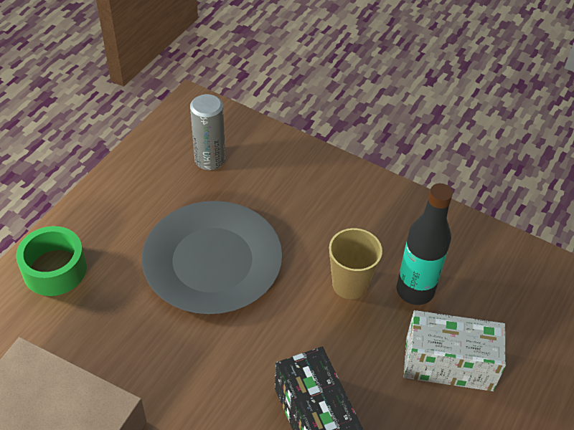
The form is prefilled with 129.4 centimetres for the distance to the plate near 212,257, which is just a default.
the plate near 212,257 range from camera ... 131 centimetres
